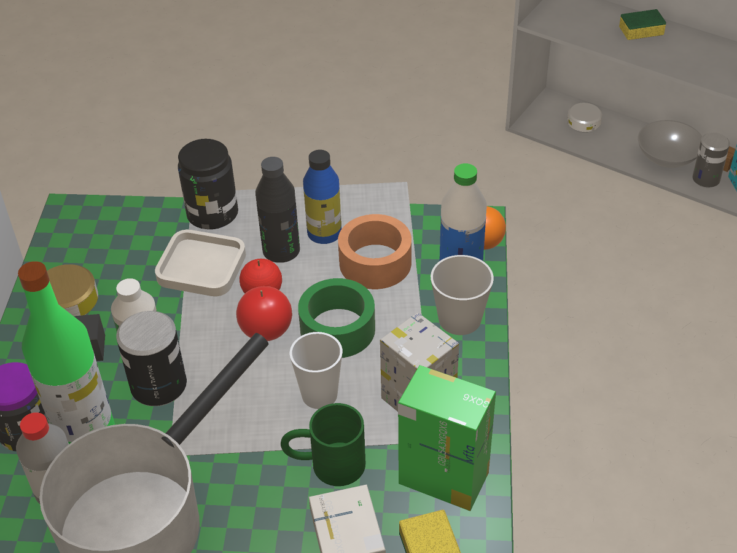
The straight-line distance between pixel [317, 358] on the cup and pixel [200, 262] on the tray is 0.9 feet.
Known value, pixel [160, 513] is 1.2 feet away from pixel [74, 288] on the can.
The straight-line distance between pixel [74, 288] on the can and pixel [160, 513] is 1.2 feet.
